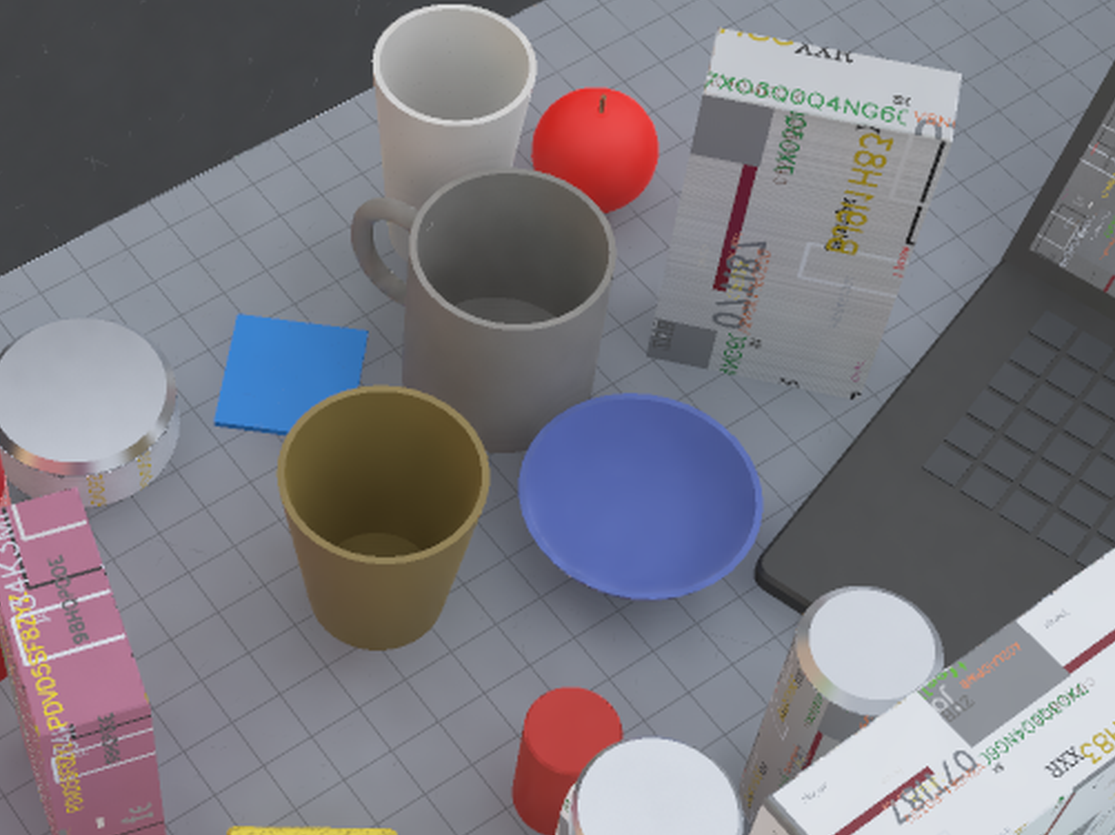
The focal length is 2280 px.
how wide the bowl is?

10.3 centimeters

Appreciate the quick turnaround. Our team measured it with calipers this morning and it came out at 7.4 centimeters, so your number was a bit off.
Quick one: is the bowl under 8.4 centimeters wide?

yes

